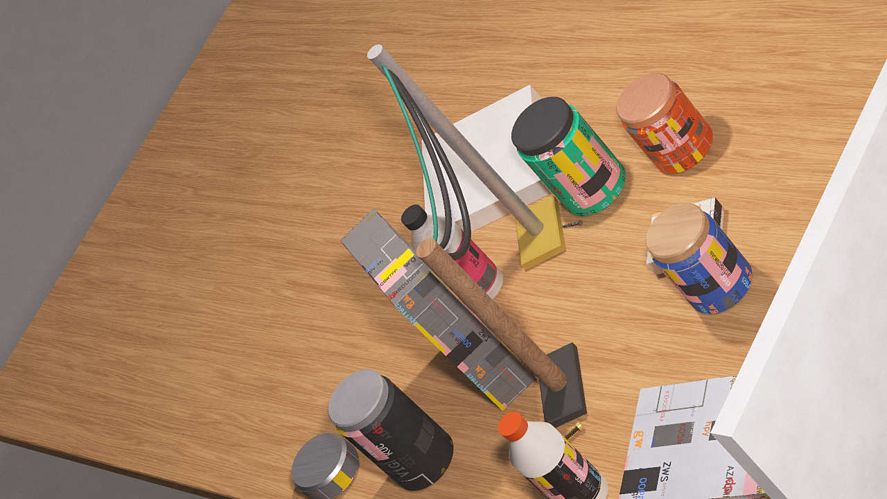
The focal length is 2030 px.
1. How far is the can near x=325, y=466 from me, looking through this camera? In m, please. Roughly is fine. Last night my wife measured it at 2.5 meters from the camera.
2.5 meters
